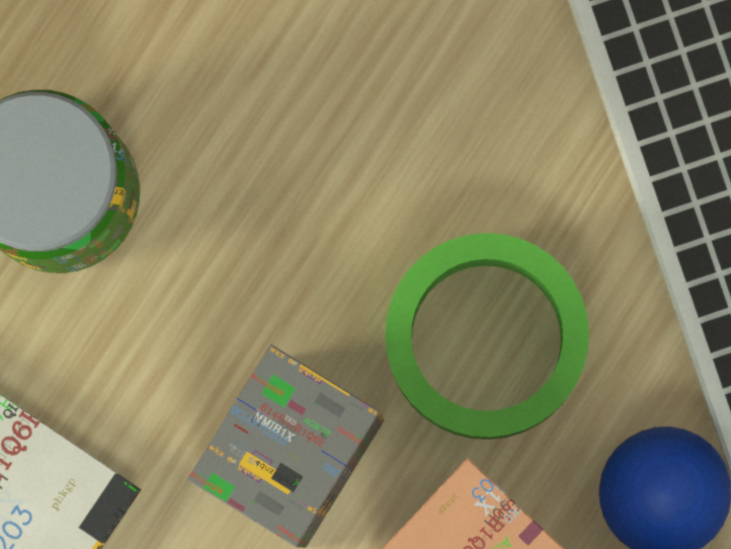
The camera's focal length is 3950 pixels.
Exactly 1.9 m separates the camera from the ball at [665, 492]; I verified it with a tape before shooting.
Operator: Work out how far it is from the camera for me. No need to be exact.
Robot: The camera is 1.9 m from the ball at [665, 492].
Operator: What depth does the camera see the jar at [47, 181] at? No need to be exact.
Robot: The camera is 1.9 m from the jar at [47, 181].
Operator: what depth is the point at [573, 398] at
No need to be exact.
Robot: The camera is 2 m from the point at [573, 398].
